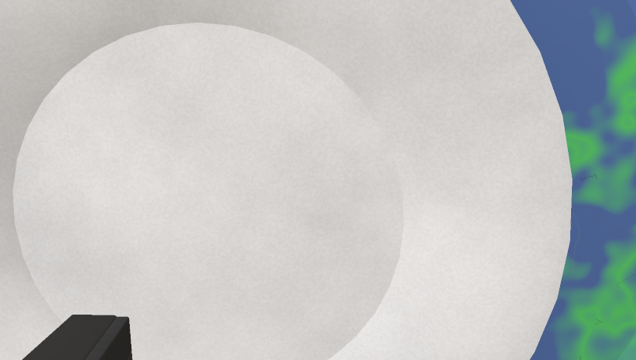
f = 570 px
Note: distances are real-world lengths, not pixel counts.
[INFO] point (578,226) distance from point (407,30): 7.5 cm
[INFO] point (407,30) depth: 13.6 cm
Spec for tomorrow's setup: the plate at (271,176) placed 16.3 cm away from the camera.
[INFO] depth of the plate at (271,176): 15.3 cm
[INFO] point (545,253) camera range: 14.8 cm
